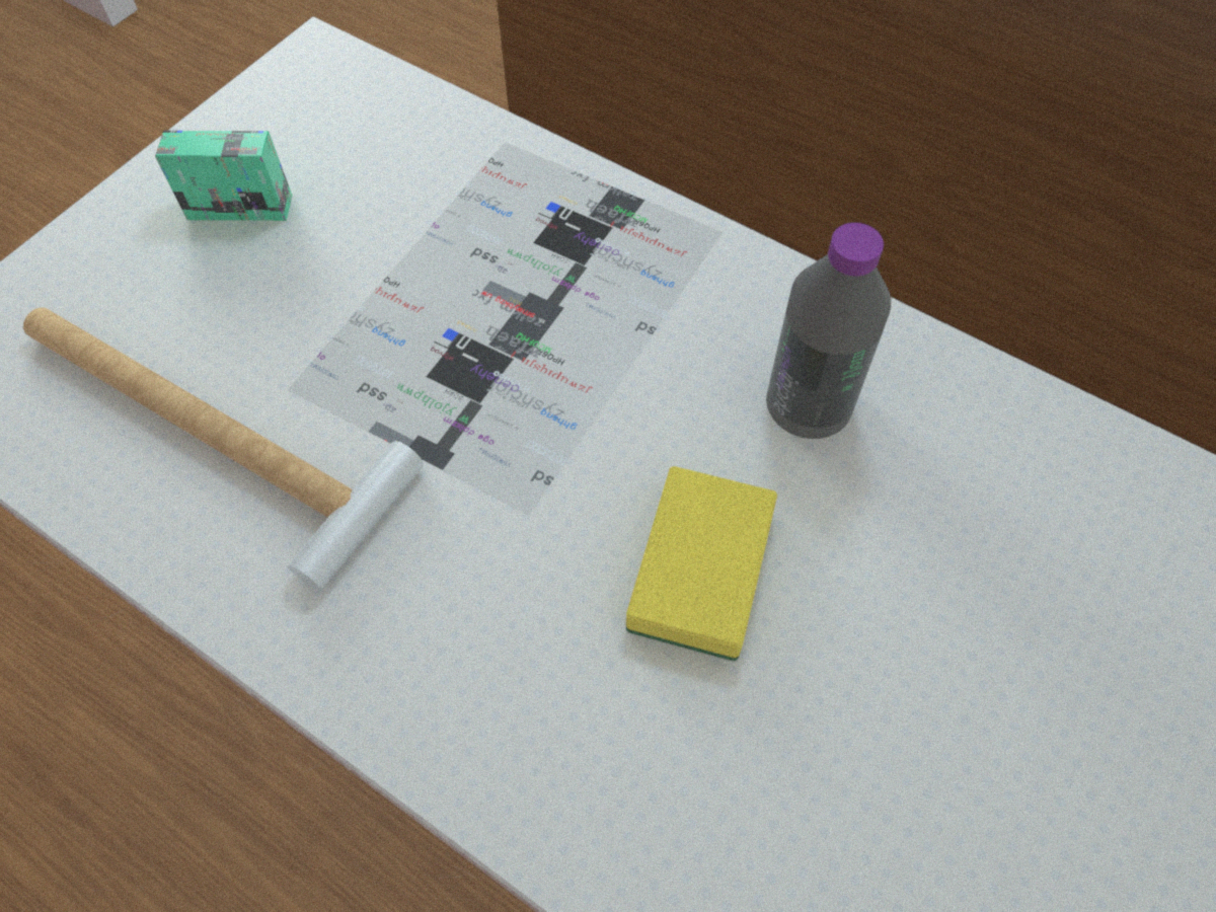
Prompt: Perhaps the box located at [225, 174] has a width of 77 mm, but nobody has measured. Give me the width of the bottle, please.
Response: The physical width of the bottle comes out to 60 mm.

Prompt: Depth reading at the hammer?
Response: Measured from the camera, the hammer is 706 mm away.

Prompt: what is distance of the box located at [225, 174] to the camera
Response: The box located at [225, 174] sits 801 mm from the camera.

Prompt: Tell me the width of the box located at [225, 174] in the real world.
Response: The box located at [225, 174] has a width of 90 mm.

